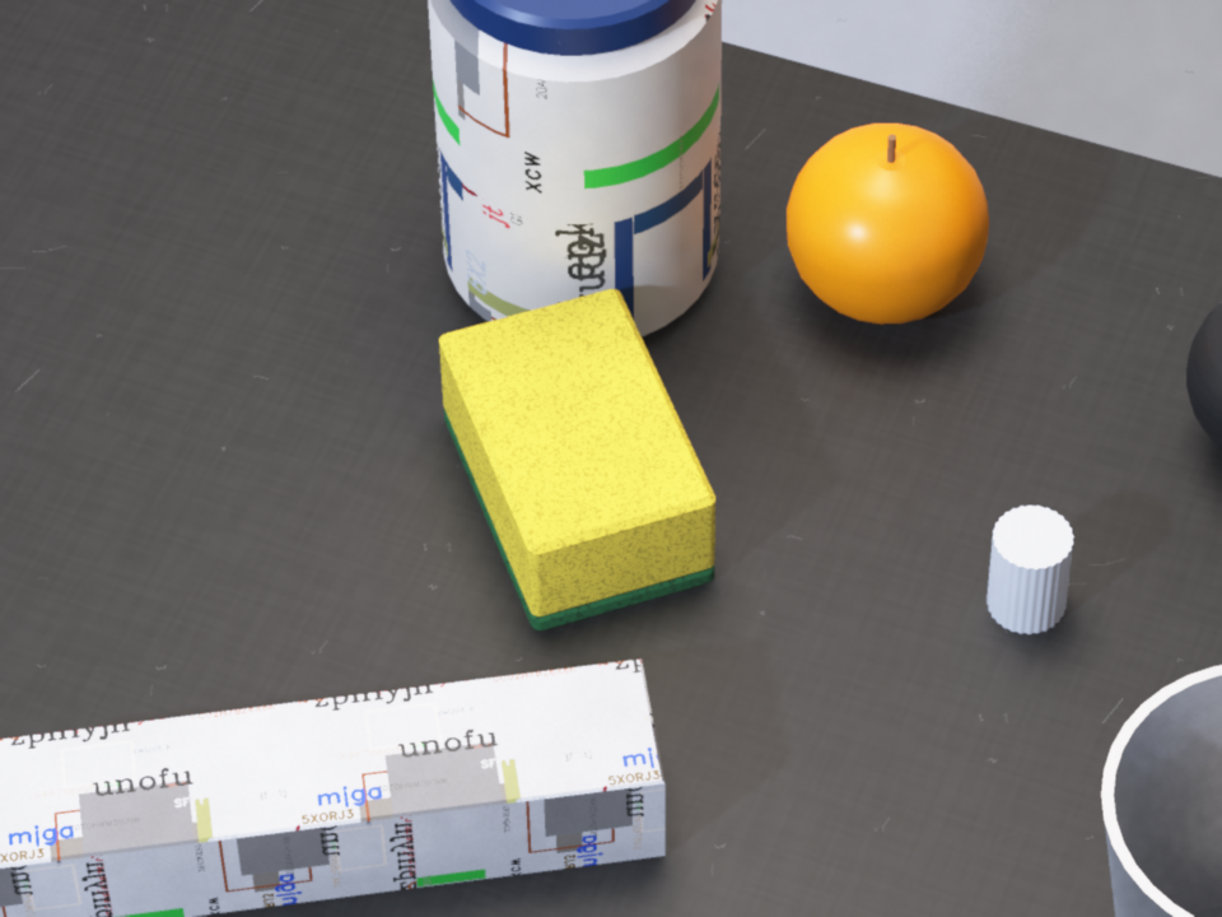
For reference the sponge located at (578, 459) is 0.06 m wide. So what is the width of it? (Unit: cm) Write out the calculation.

Actual span = 6.0 cm (given)
So the width is 6.0 cm.
